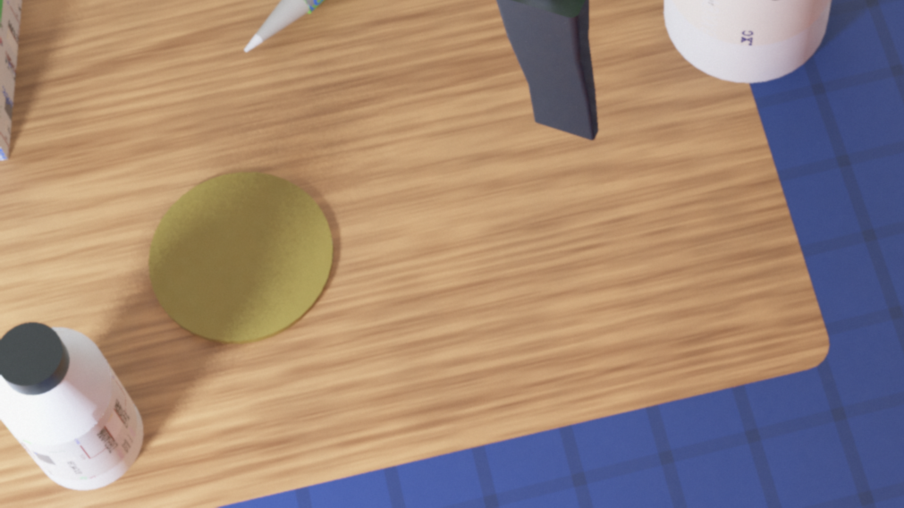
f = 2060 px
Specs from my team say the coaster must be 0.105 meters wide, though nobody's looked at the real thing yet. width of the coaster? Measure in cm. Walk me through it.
Depth ≈ 104.6 cm
Edges: (157, 299), (324, 216)
Span in pixels = √((324 − 157)² + (299 − 216)²) = 186 px
Actual span = depth × span in pixels / focal length = 104.6 × 186 / 2060 = 9.4 cm
